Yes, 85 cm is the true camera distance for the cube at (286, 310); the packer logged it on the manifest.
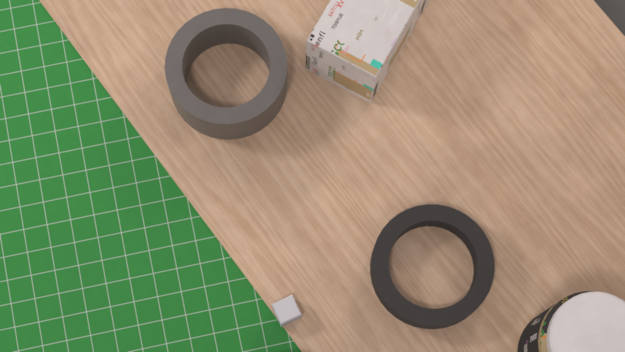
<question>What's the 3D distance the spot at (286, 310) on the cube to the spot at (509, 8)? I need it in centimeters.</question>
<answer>About 29.2 cm.</answer>
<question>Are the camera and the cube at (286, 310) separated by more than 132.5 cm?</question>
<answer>No.</answer>
